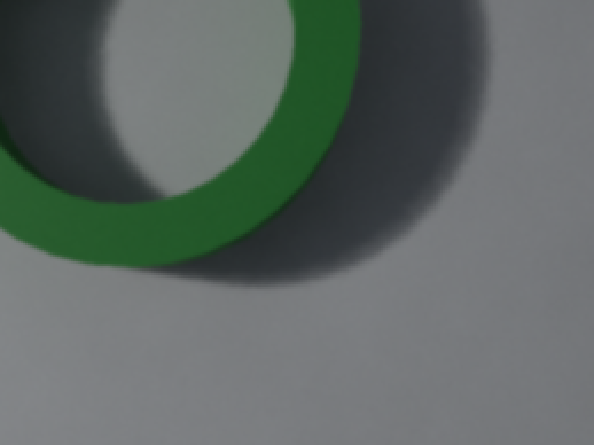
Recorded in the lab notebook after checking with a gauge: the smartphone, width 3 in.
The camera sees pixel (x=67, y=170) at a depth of 11.3 in.
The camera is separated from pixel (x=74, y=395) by 11.2 in.
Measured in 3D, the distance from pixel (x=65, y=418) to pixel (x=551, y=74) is 5.6 in.
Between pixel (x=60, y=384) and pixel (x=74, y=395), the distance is 0.2 in.
